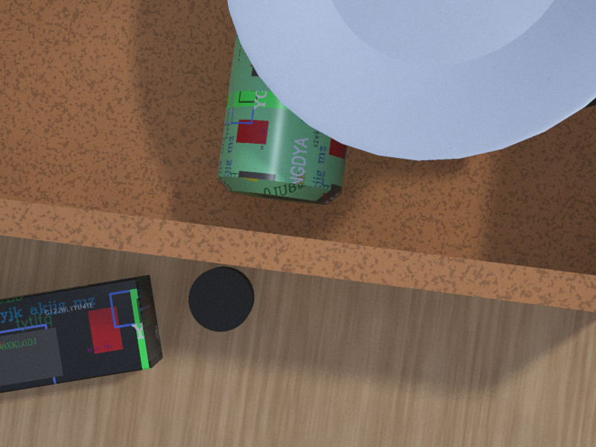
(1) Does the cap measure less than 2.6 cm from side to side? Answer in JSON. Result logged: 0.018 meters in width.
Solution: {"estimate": true}
